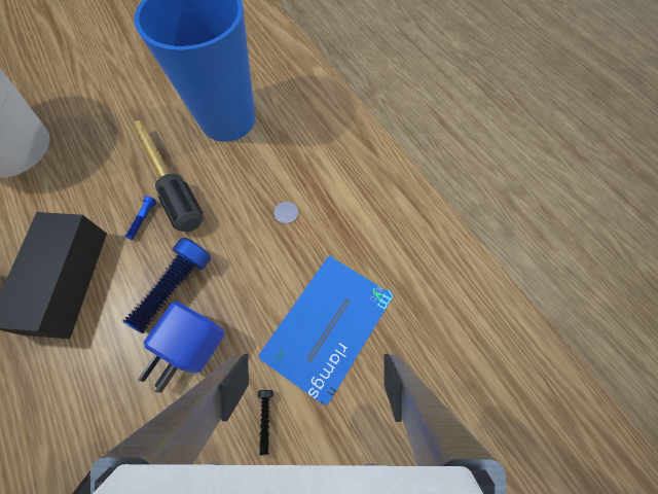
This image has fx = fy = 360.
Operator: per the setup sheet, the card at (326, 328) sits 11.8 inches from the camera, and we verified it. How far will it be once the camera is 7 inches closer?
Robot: 4.8 inches.
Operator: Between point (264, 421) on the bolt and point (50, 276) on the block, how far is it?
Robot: About 7.9 inches.
